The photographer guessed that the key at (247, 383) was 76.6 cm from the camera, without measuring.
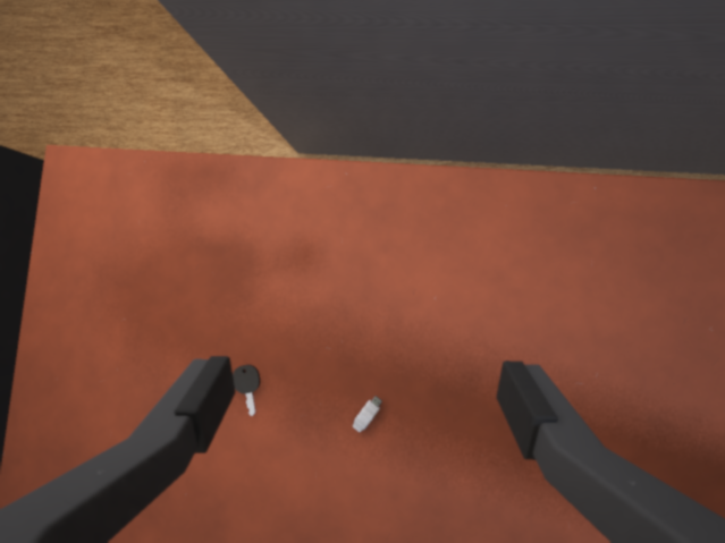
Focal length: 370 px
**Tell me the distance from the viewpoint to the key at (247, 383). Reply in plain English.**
Roughly 35.3 cm.

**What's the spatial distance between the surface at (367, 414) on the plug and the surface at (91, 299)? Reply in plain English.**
Straight line: 31.3 cm.

